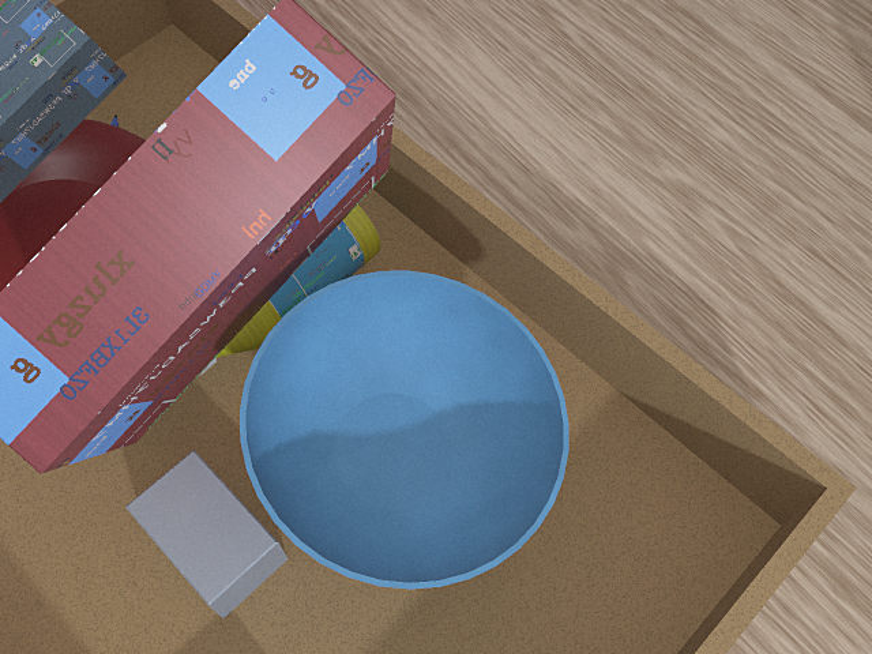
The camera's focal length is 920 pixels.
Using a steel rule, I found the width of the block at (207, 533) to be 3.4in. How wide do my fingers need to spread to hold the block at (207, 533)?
3.4in

